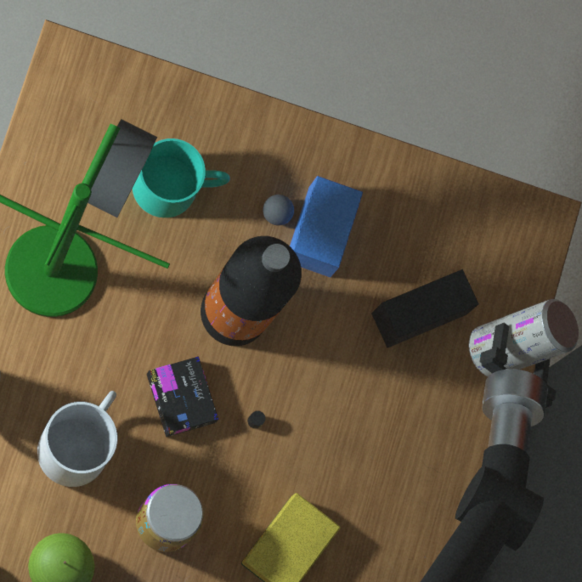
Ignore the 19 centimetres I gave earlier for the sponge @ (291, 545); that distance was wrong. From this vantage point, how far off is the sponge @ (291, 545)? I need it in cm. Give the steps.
Actual span ~ 7.3 cm
Endpoints: (267, 527), (314, 562)
Apparent span = sqrt((314 - 267)**2 + (562 - 527)**2) = 59 px
Focal length ~ 2560 px
Depth = focal length * actual span / apparent span = 2560 * 7.3 / 59 = 316.7 cm
